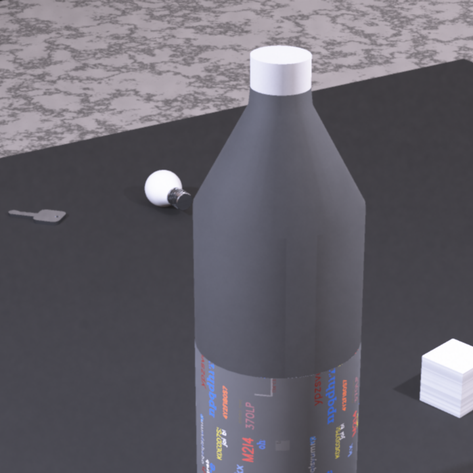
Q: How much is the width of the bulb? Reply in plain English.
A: Approximately 3.1cm.
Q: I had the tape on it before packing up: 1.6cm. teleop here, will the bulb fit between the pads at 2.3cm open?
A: yes
